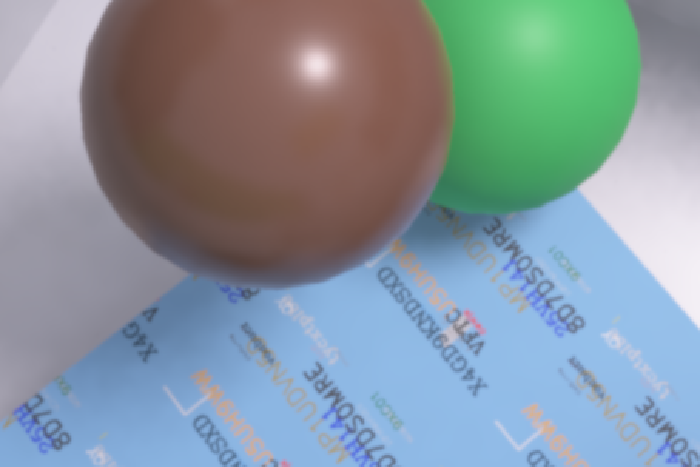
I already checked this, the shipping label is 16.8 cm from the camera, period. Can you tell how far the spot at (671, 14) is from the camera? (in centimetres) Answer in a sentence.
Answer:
Relative to the camera, the spot at (671, 14) sits at a depth of 34.7 cm.
